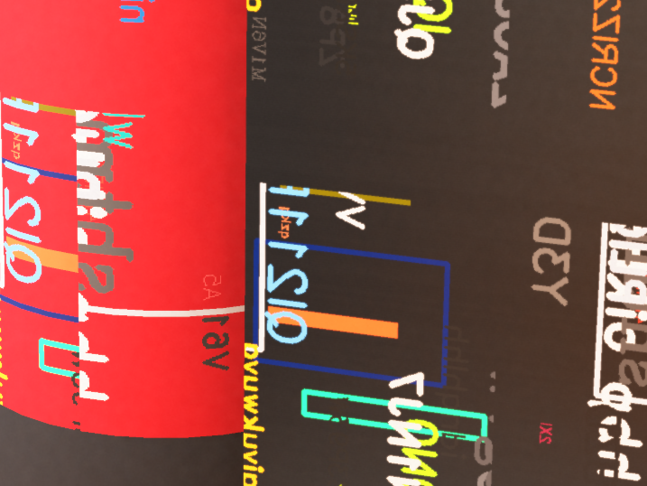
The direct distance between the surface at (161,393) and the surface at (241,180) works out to 4.9 cm.
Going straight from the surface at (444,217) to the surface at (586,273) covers 2.4 cm.
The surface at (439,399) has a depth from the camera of 44.6 cm.
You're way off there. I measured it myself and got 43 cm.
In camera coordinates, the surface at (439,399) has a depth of 43 cm.
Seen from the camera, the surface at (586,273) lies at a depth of 41.6 cm.
